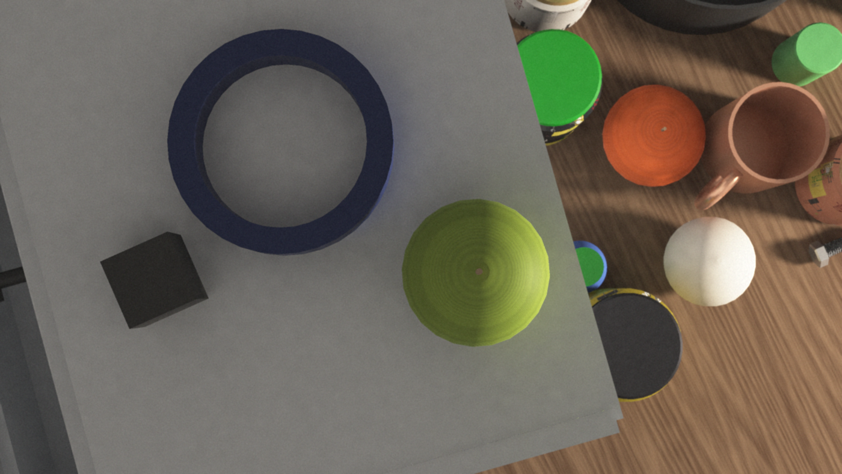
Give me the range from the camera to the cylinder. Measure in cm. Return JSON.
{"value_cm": 103.4}
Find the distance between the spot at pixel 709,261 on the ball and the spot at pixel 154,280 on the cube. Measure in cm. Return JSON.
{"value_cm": 57}
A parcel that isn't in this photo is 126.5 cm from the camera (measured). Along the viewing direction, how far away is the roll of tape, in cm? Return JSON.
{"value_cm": 57.9}
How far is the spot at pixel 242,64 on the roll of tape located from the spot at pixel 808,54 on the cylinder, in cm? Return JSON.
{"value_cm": 59.9}
